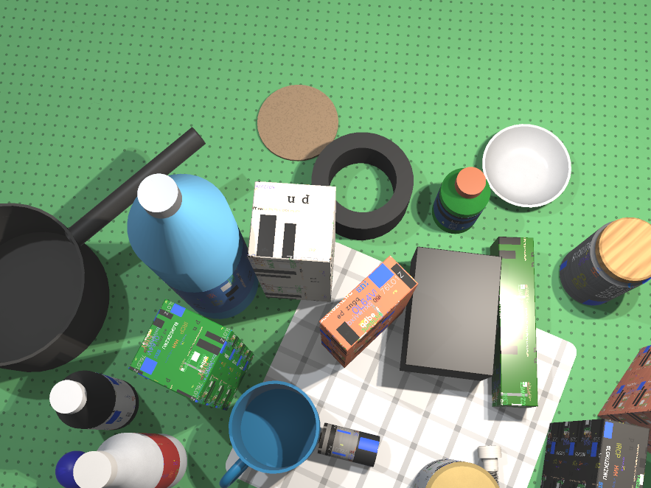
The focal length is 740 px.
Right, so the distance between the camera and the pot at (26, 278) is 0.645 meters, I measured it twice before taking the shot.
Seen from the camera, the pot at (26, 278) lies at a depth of 0.645 meters.
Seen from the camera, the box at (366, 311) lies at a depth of 0.51 meters.
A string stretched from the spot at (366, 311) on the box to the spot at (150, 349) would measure 0.148 meters.
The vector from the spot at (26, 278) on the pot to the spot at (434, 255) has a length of 0.354 meters.
